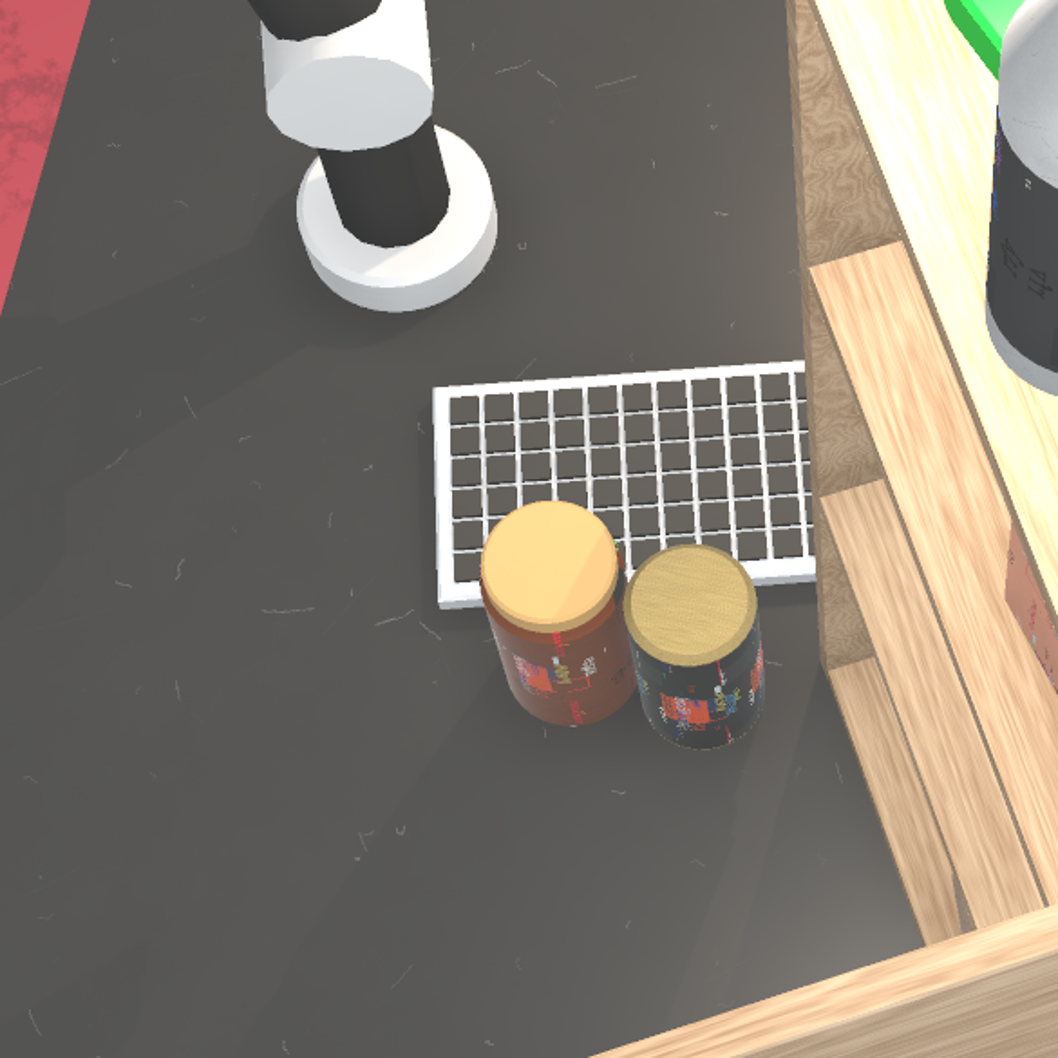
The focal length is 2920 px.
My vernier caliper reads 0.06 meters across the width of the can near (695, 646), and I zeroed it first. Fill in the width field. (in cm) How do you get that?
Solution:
Physical span = 6.0 cm (given)
There's nothing to calculate: the width is 6.0 cm.
